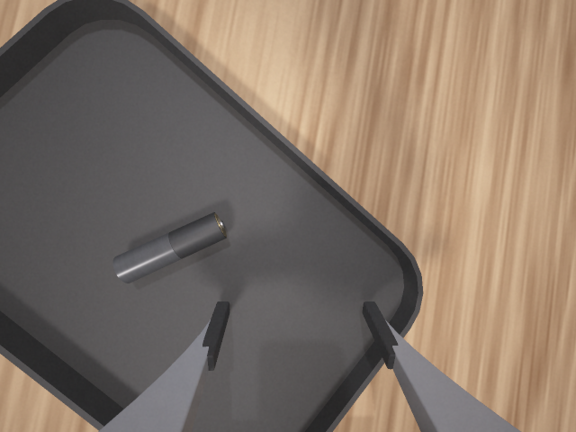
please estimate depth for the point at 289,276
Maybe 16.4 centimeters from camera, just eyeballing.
13.7 centimeters

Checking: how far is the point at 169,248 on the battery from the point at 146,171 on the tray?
4.4 centimeters

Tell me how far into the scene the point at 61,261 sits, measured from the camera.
12.6 centimeters

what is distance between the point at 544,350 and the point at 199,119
24.1 centimeters

